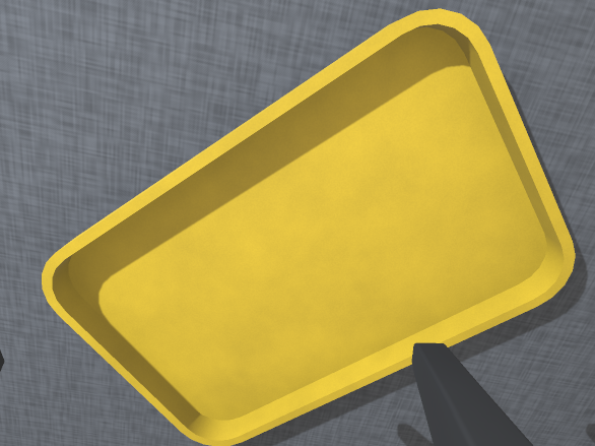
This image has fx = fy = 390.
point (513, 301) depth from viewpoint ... 8 inches.
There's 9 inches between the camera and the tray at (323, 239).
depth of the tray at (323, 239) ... 9 inches.
